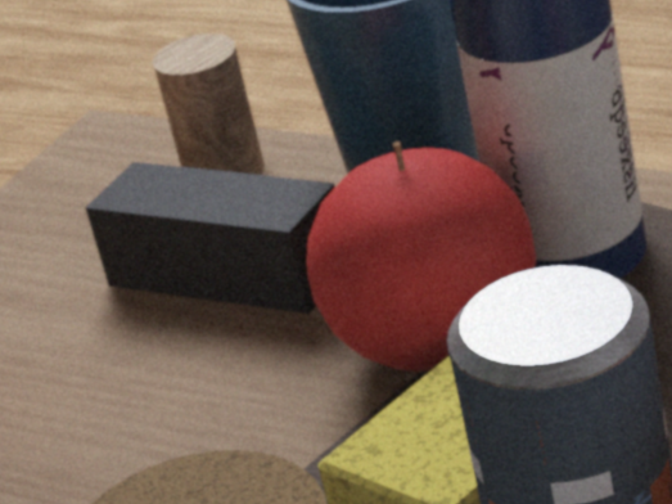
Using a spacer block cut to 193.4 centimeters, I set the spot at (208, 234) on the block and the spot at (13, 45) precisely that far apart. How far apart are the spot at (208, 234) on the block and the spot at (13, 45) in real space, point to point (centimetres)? 193.4
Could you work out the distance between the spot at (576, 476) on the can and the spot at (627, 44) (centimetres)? 189.7
